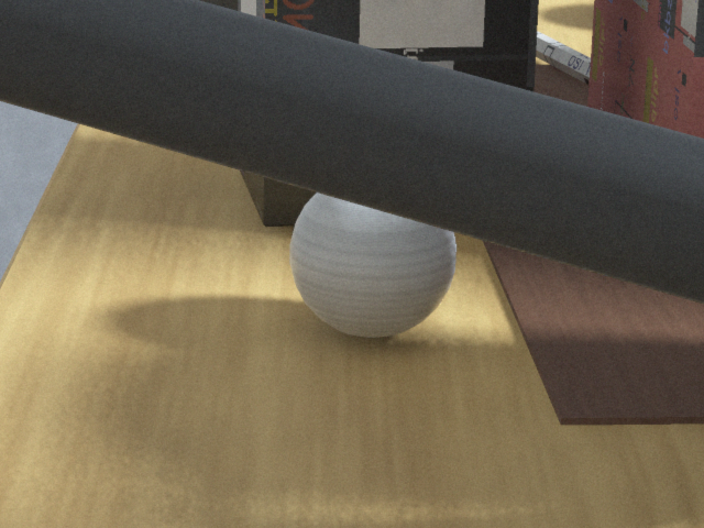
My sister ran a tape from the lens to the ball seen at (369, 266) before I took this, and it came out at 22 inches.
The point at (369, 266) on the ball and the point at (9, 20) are 9 inches apart.
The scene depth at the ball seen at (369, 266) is 22 inches.
